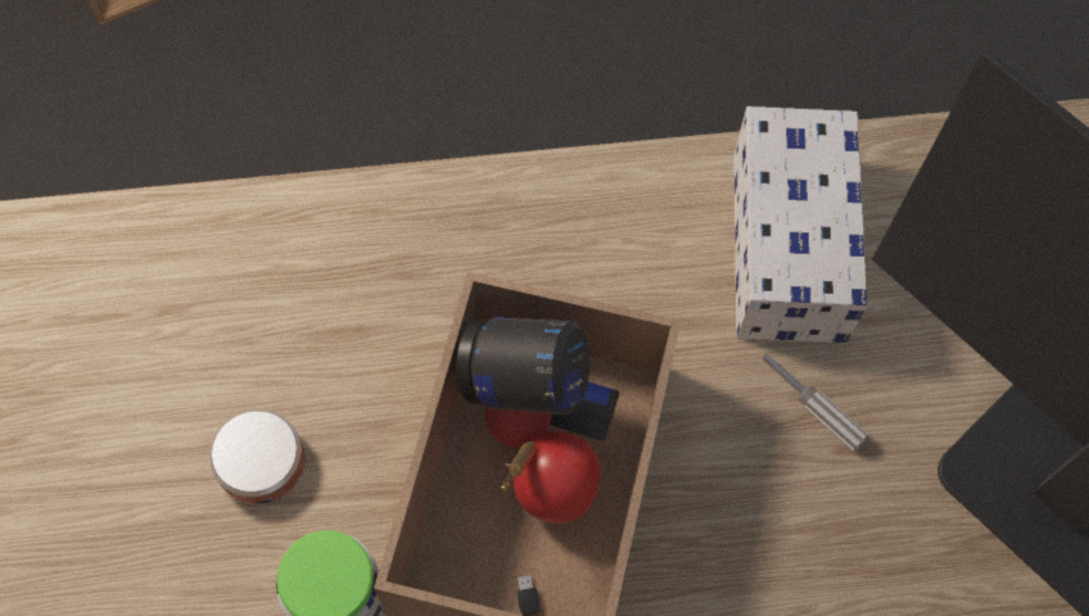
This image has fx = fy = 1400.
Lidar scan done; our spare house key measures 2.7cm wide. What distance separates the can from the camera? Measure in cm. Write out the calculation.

True size: about 8.2 cm
Edges: (216, 477), (298, 436)
Size in pixels = sqrt((298 - 216)^2 + (477 - 436)^2) = 92 px
Depth = focal length * true size / size in pixels = 1400 * 8.2 / 92 = 124.8 cm
